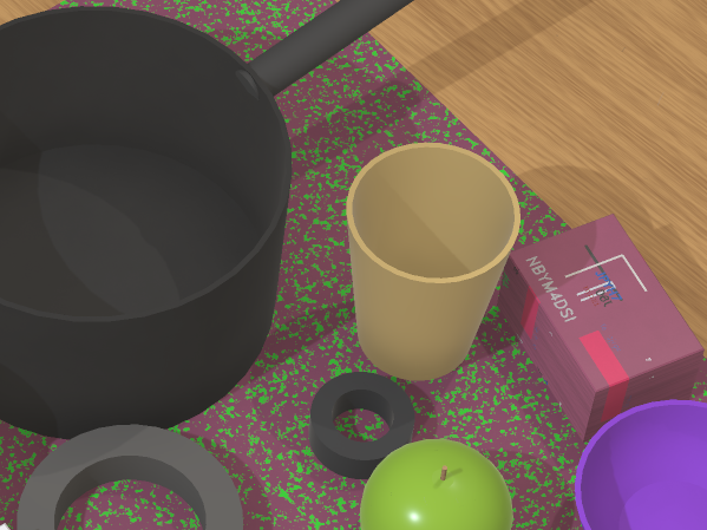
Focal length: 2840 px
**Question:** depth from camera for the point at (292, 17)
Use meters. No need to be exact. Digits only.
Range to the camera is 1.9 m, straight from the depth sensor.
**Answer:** 1.9

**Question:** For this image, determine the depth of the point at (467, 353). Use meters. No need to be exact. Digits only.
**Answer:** 1.8

